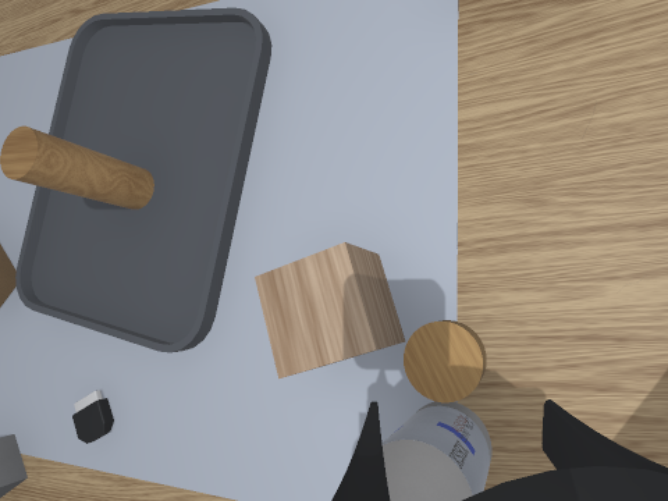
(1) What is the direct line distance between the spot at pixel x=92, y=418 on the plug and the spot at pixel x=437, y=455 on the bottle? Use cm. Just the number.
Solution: 27.5
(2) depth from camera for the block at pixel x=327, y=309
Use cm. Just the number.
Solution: 21.9
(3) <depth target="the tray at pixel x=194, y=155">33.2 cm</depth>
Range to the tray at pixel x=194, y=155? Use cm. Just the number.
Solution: 33.2
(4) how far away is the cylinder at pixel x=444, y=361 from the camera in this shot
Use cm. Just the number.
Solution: 22.6
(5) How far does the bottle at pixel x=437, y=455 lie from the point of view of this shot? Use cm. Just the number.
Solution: 16.1
